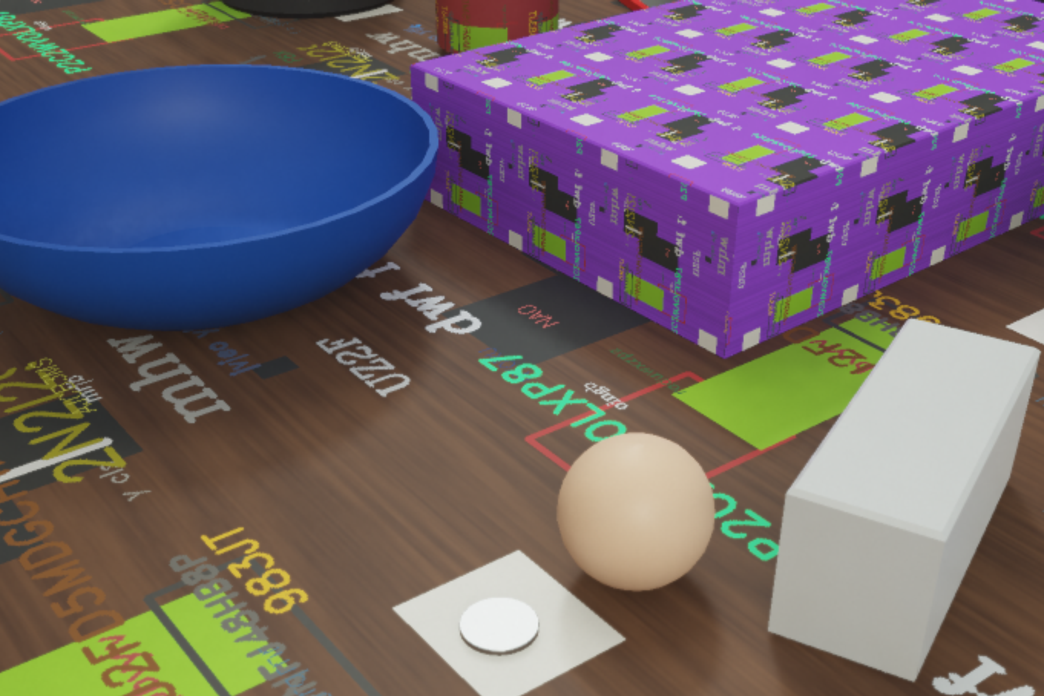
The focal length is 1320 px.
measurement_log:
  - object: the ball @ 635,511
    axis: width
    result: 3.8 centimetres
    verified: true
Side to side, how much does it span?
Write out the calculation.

Physical size = 3.8 cm (from the question)
No estimate is needed, so the answer is 3.8 cm.
